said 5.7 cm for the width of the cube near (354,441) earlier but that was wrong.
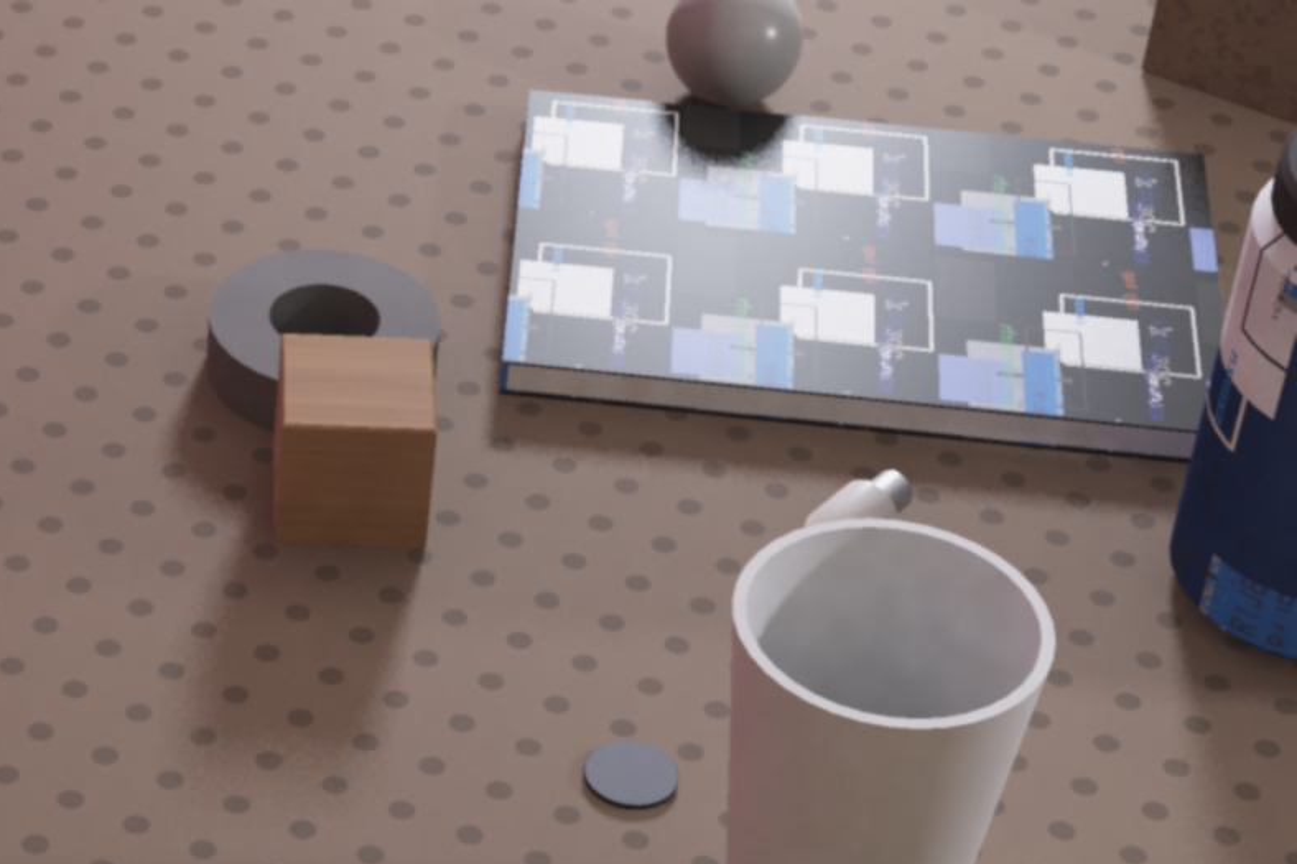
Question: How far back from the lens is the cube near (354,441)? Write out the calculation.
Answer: Actual size ~ 4.3 cm
Edges: (275, 438), (435, 444)
Size in the image = sqrt((435 - 275)**2 + (444 - 438)**2) = 160 px
Focal length ~ 4160 px
Depth = focal length * actual size / size in the image = 4160 * 4.3 / 160 = 111.8 cm
